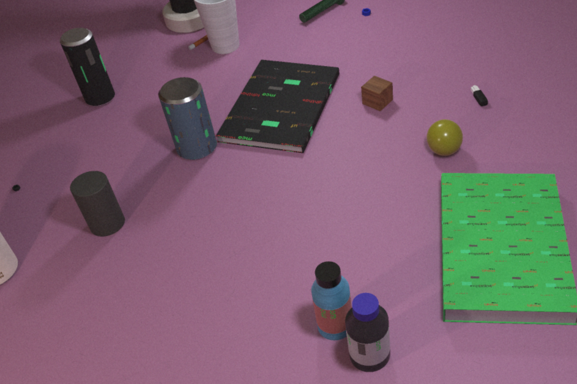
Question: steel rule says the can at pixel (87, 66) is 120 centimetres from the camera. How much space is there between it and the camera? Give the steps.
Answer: Distance from the camera = 120.0 cm (given)
No estimate is needed, so the answer is 120.0 cm.
